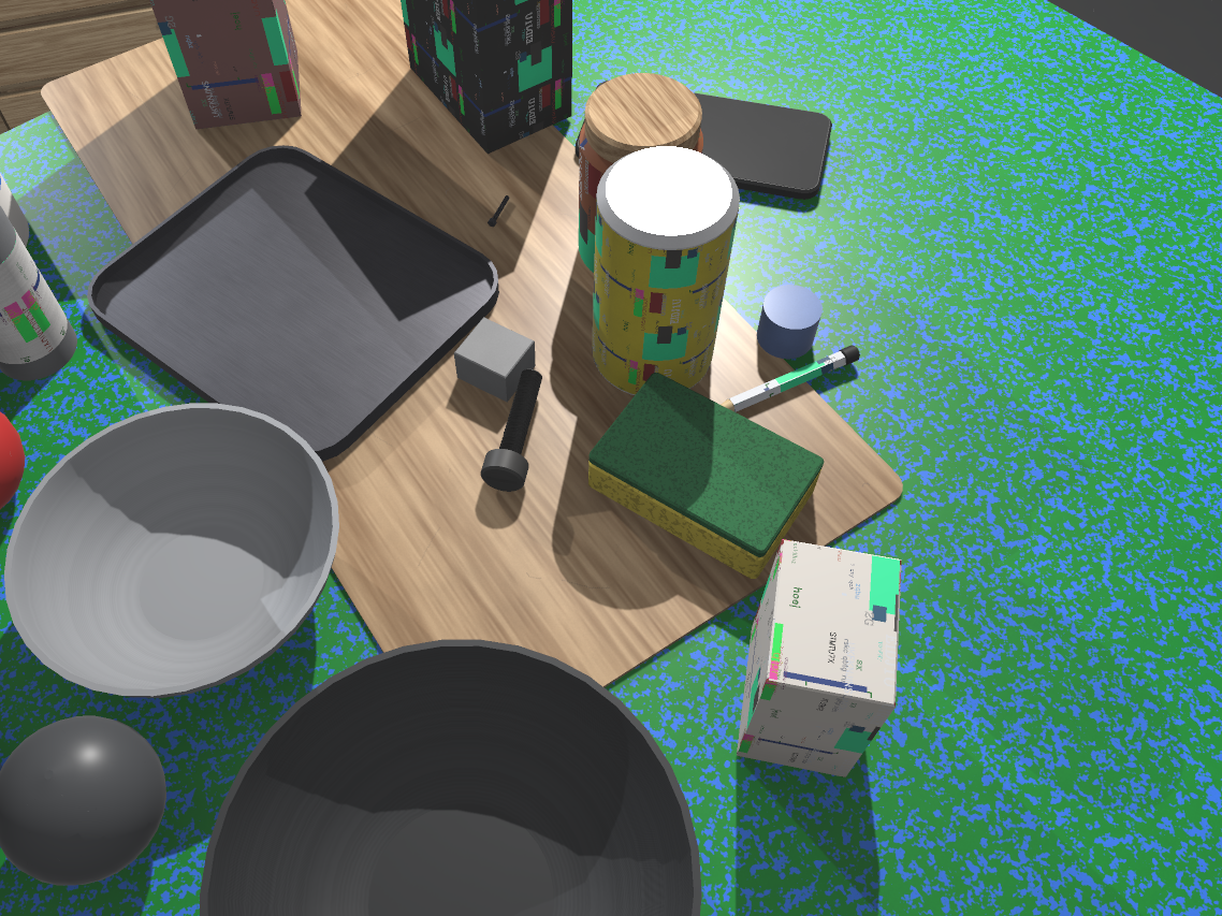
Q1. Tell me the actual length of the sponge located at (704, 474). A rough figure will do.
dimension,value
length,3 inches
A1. 3 inches.

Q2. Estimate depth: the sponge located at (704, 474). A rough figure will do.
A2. Roughly 16 inches.

